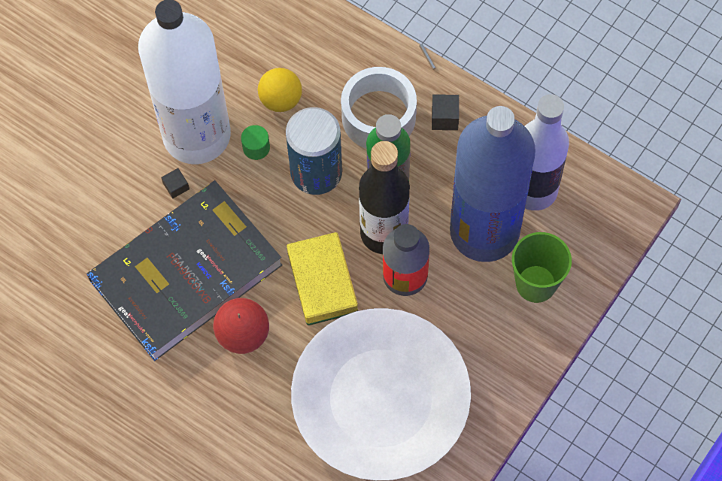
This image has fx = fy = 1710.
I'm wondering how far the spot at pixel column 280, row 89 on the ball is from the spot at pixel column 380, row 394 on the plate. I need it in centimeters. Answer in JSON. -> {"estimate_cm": 41}
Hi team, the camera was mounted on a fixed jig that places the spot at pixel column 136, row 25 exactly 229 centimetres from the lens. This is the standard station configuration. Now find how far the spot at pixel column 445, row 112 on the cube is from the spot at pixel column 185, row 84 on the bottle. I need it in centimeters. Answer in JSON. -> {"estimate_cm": 37}
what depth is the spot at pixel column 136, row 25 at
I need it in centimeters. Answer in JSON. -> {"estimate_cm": 229}
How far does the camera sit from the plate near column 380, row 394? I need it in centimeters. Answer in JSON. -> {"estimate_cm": 209}
